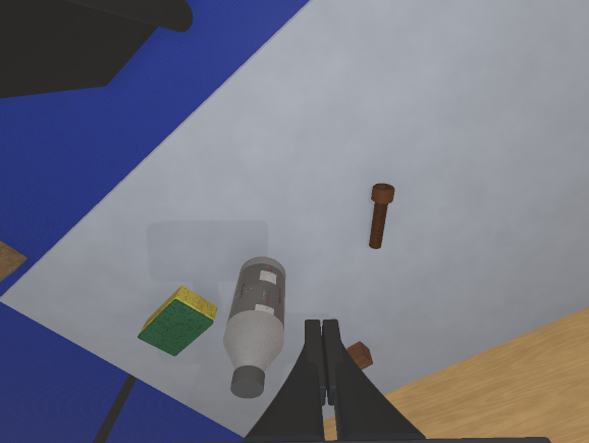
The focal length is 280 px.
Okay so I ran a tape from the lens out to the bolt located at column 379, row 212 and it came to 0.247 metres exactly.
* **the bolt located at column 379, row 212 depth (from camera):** 0.247 metres
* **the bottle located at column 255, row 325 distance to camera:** 0.213 metres
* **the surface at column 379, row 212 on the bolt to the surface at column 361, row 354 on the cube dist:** 0.187 metres
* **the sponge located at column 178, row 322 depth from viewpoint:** 0.296 metres
